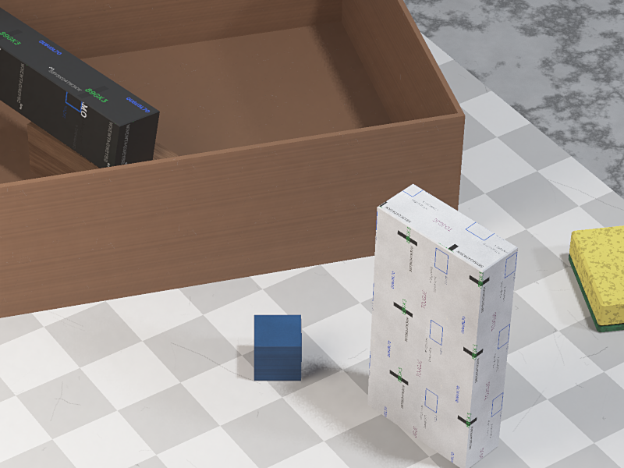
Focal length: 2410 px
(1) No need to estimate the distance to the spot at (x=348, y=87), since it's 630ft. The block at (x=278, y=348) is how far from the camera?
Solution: approximately 5.5ft
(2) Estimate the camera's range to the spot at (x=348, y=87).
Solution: Roughly 6.4ft. The 630ft figure must have the wrong number or unit.
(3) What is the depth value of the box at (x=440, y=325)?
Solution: approximately 5.2ft
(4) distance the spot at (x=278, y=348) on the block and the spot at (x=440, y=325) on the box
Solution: approximately 0.5ft
